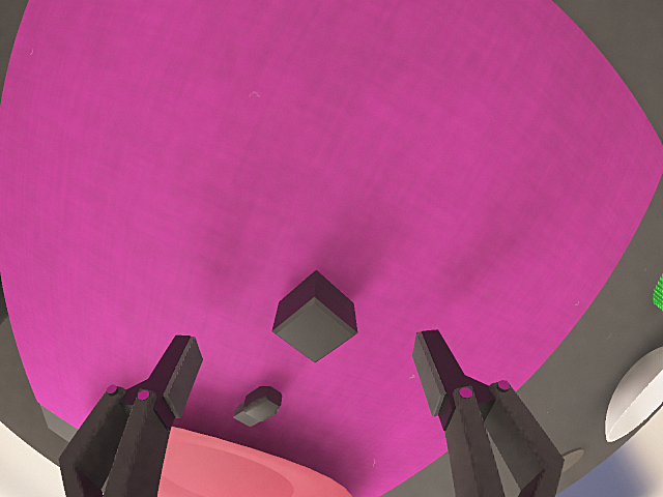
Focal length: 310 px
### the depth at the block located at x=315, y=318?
10.9 centimetres

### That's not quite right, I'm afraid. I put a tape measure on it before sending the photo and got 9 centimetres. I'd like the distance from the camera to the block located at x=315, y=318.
9 centimetres

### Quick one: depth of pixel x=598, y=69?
7.3 centimetres

